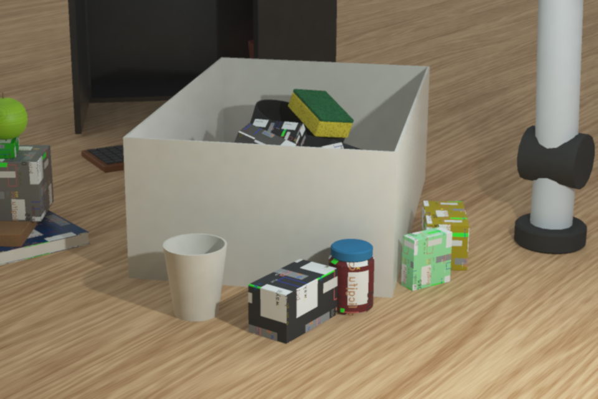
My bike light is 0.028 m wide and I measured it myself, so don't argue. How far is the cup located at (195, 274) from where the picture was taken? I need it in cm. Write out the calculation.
True span ≈ 7.5 cm
Opposite edges: (168, 281), (223, 272)
Apparent span = √((223 − 168)² + (281 − 272)²) = 56 px
Focal length ≈ 1200 px
Distance from the camera = focal length × true span ÷ apparent span = 1200 × 7.5 ÷ 56 = 160.7 cm
